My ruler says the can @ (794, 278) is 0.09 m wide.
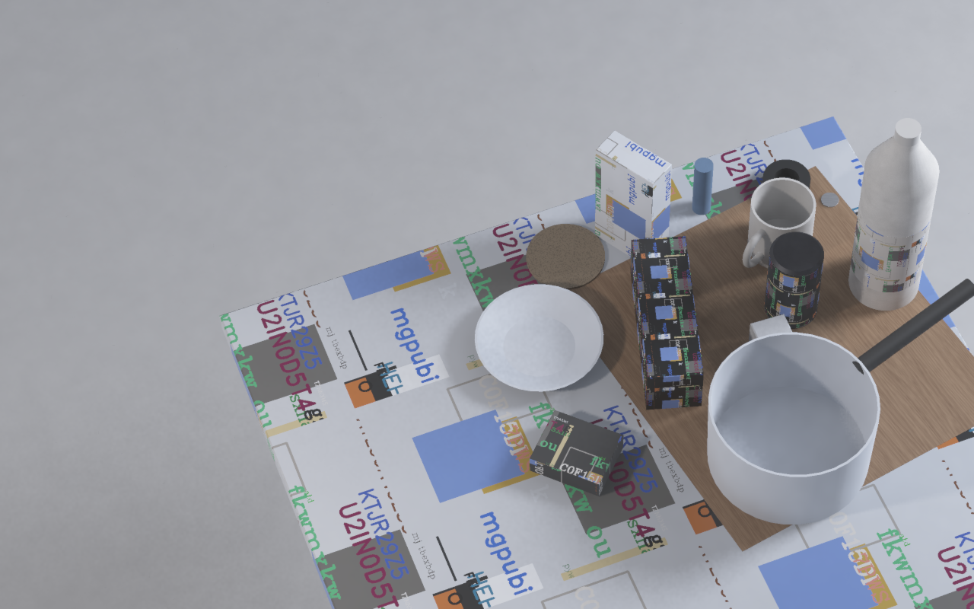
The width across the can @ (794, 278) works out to 0.09 m.
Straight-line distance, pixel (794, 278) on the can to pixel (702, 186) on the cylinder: 0.3 m.
